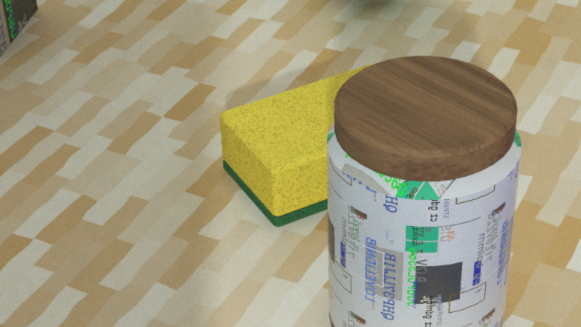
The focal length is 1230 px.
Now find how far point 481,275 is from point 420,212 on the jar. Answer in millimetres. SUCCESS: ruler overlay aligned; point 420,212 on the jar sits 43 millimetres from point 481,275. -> It's 43 millimetres.
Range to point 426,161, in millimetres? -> The depth is 421 millimetres.
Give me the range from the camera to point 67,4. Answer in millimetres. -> That's 740 millimetres.
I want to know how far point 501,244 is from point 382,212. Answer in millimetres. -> I get 51 millimetres.
